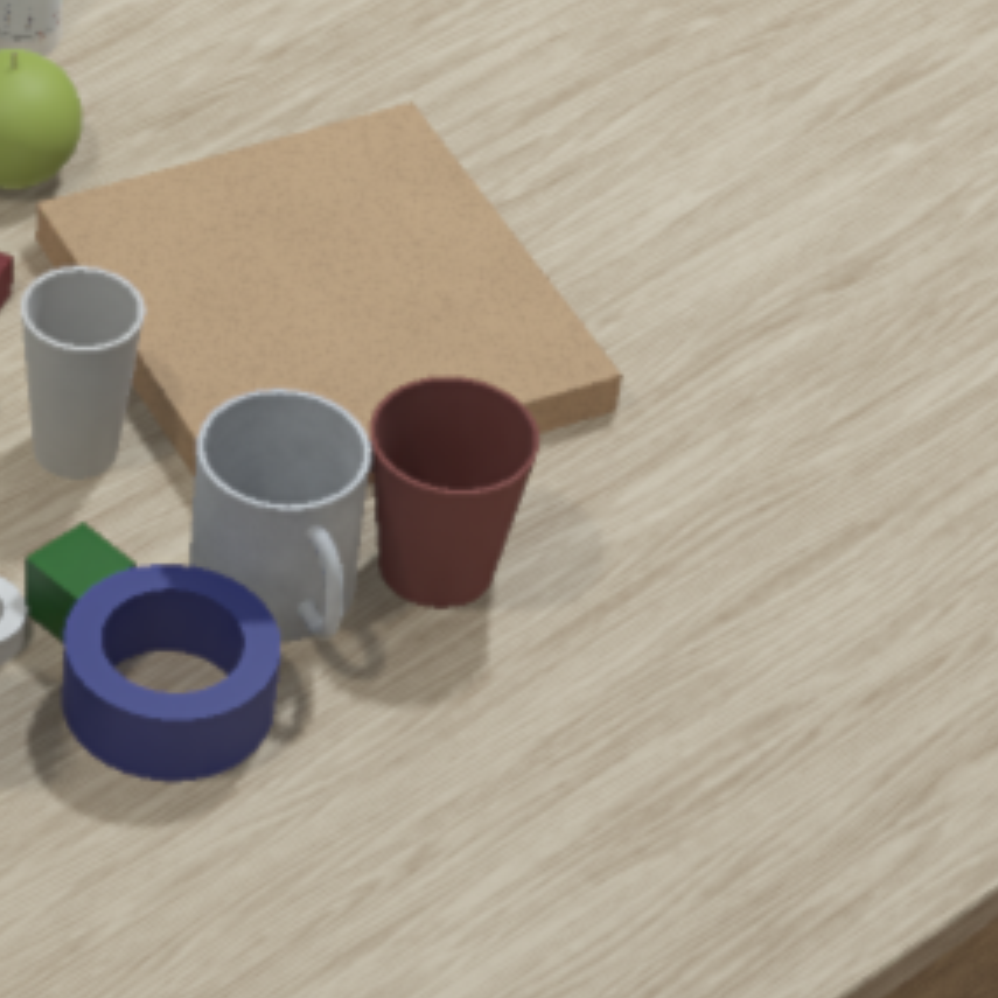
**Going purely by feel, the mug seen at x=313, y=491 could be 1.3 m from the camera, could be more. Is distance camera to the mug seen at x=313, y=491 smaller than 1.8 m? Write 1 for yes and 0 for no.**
0

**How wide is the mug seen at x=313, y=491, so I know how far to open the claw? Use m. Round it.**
0.1

